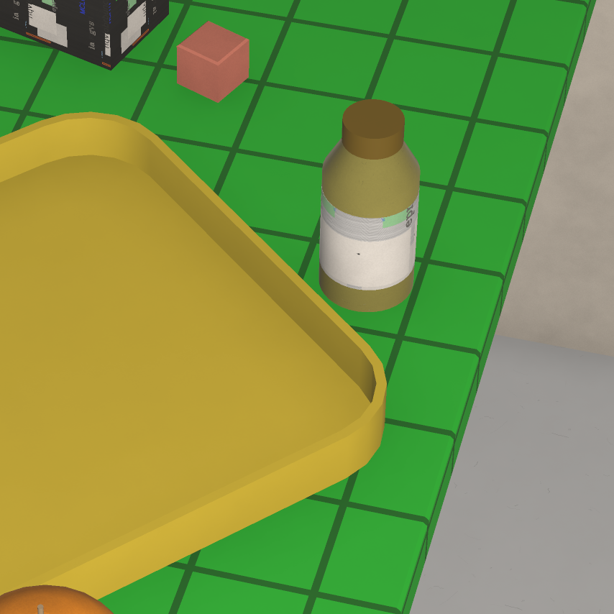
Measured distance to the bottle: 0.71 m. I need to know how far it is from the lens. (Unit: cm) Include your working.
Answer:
Distance = 71.0 cm (from the question)
There's nothing to calculate: the depth is 71.0 cm.
